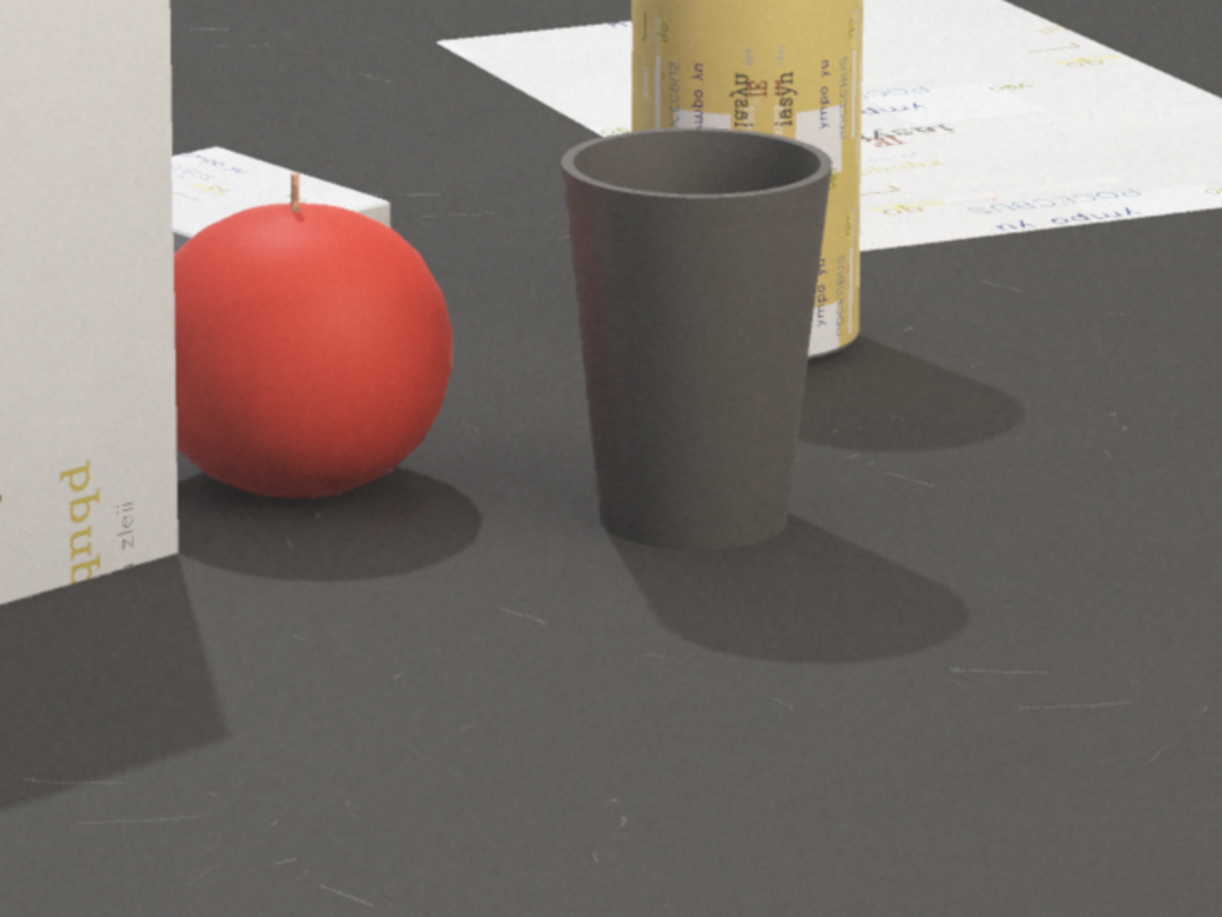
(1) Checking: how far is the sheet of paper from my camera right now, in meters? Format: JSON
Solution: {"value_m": 1.96}
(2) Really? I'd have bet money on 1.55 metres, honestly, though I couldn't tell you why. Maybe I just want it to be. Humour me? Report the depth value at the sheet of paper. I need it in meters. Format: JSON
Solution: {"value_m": 1.96}
